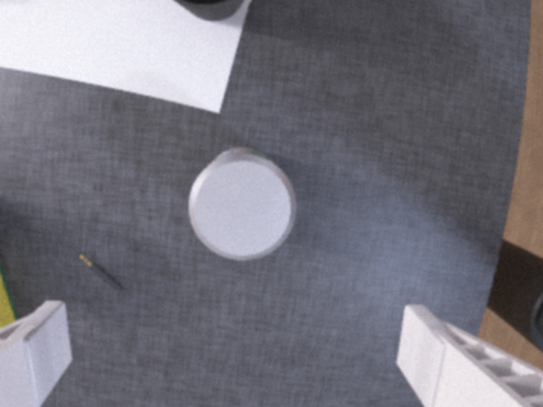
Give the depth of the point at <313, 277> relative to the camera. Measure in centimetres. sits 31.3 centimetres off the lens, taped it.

31.3 centimetres.

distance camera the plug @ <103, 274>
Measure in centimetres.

29.9 centimetres.

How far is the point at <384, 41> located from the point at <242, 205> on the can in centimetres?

16.1 centimetres.

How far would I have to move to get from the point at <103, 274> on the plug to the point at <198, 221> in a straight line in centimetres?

12.6 centimetres.

